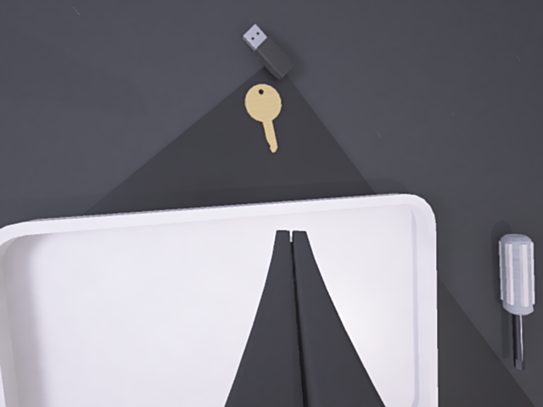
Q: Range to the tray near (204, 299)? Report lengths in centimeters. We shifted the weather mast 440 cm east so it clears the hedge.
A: Measured from the camera, the tray near (204, 299) is 22 cm away.
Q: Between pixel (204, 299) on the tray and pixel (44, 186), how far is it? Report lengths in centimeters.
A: The straight-line distance between pixel (204, 299) on the tray and pixel (44, 186) is 13 cm.
